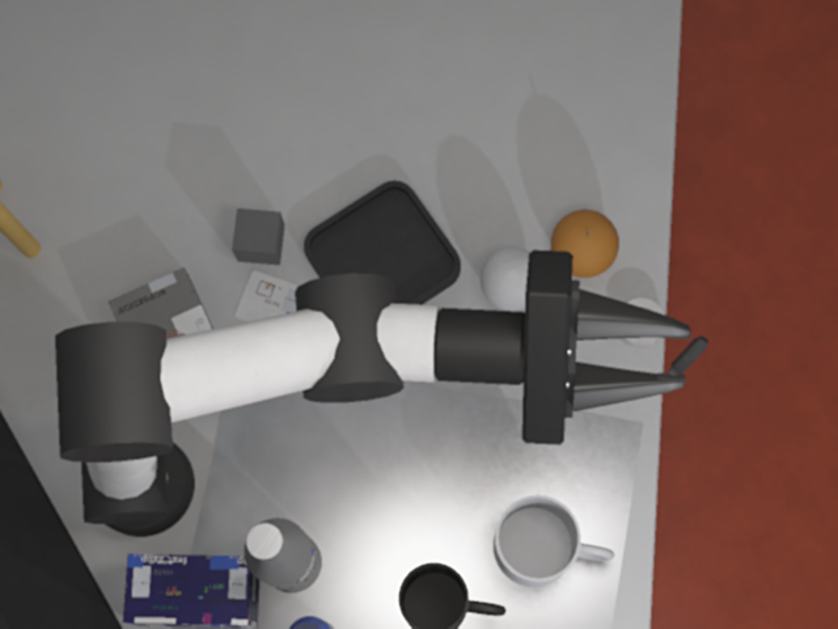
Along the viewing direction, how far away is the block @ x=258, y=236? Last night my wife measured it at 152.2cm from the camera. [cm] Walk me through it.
Distance from the camera: about 152.2 cm (as stated)
So the depth is 152.2 cm.
